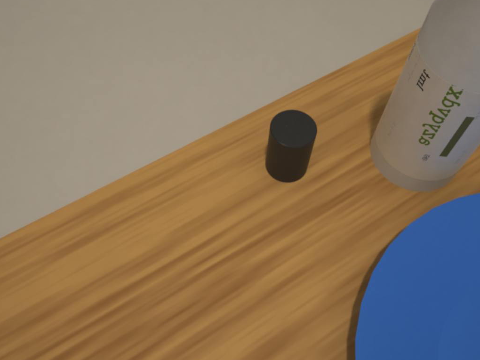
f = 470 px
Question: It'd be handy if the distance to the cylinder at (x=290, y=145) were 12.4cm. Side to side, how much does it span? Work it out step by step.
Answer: Distance from the camera ≈ 29.0 cm
Edges: (268, 140), (311, 151)
Apparent span = sqrt((311 - 268)^2 + (151 - 140)^2) = 44 px
Physical span = distance from the camera * apparent span / focal length = 29.0 * 44 / 470 = 2.7 cm
